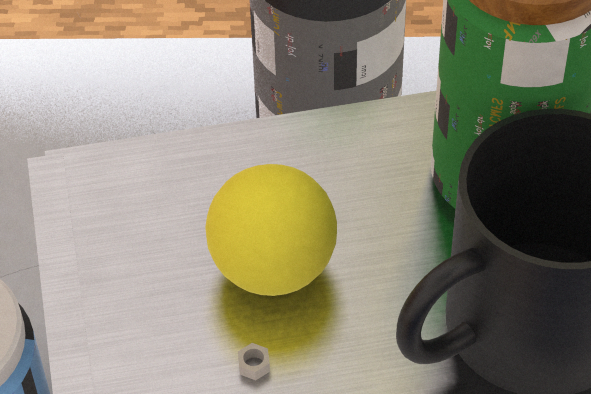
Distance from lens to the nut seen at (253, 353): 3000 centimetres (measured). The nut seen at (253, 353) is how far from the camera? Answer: That 3000 centimetres doesn't fit this picture. I'd estimate 66.4 centimetres.
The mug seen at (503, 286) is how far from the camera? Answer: About 60.3 centimetres
